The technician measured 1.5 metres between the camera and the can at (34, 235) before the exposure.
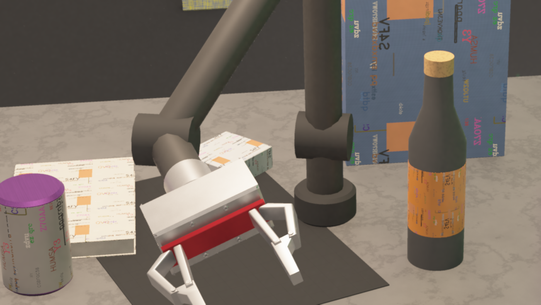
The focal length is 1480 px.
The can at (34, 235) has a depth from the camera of 1.5 metres.
